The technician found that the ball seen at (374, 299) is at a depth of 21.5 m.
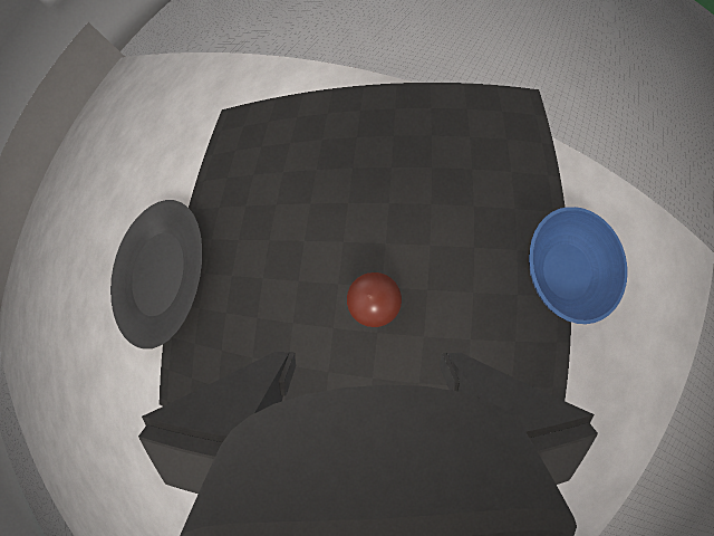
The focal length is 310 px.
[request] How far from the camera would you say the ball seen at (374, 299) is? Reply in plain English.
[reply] 21.5 m can't be right. It looks like about 21.5cm.
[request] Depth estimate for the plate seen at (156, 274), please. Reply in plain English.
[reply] Around 32.2cm.
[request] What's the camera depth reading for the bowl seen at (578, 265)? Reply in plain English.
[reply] Close to 21.8cm.
